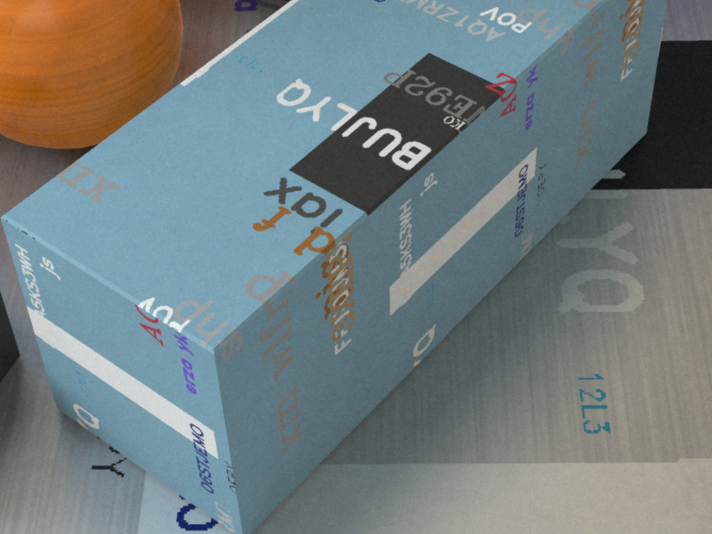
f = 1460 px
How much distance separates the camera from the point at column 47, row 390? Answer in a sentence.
It's about 397 millimetres away.
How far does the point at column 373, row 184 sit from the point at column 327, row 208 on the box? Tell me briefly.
approx 13 millimetres
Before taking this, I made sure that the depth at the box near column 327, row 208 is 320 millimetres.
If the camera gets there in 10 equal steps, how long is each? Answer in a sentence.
That would be 32 millimetres.
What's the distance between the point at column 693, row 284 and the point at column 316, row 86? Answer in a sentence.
It comes to 121 millimetres.
